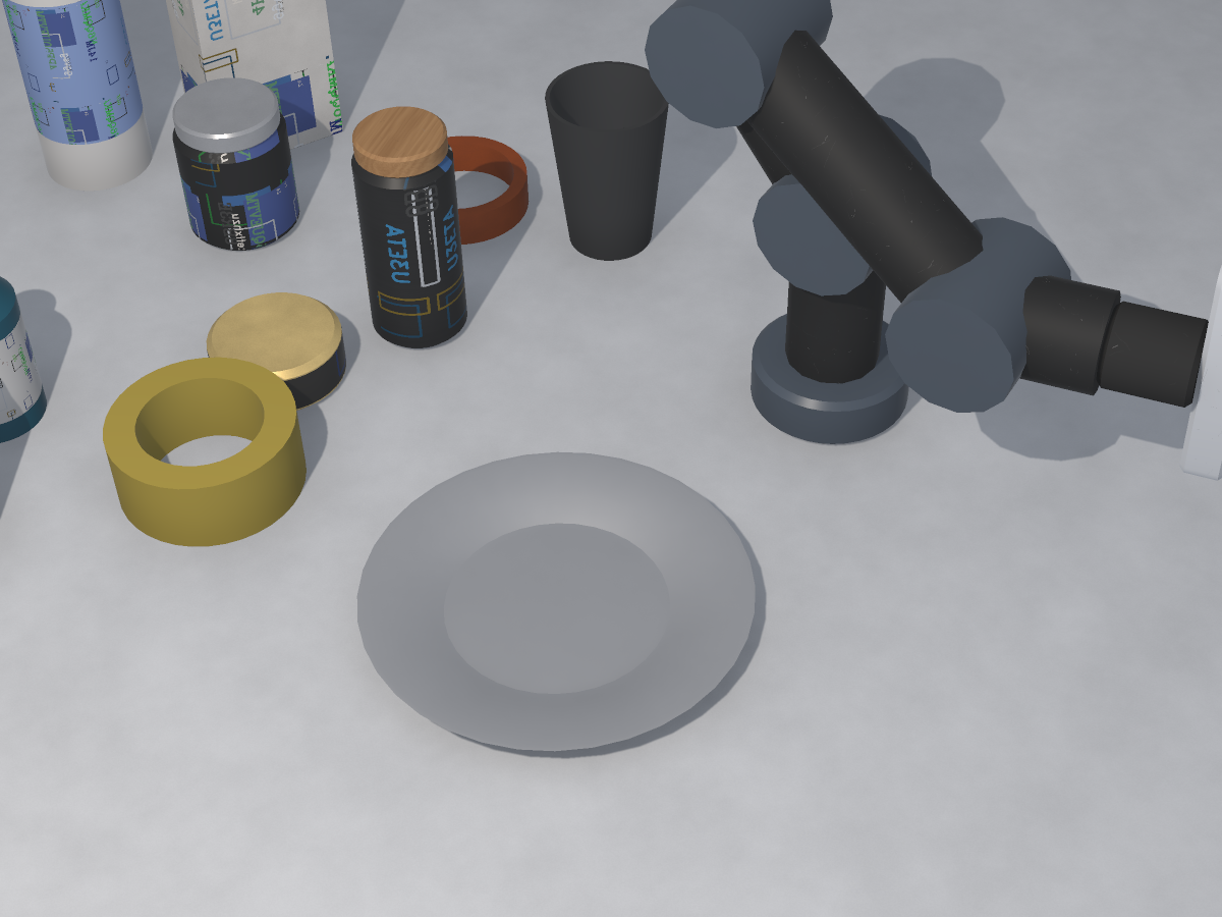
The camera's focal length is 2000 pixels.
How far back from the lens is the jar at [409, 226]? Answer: 48 inches.
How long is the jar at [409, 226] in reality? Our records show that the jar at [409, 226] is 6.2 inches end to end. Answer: 6.2 inches.
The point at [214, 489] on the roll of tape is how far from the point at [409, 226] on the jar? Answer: 8.1 inches.
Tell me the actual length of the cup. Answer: 5.1 inches.
